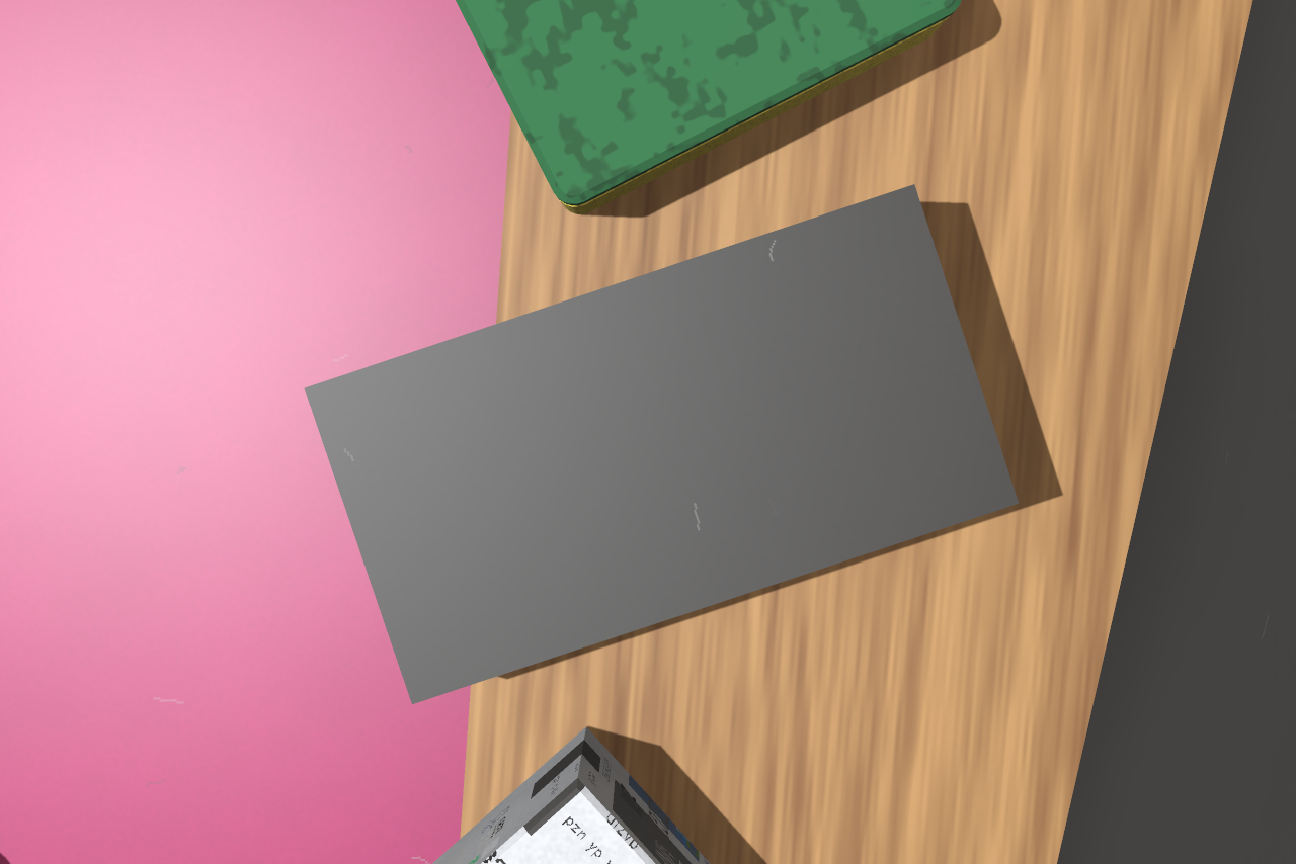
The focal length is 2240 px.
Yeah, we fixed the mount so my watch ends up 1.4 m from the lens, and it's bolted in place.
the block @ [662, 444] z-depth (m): 0.279
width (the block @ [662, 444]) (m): 0.042
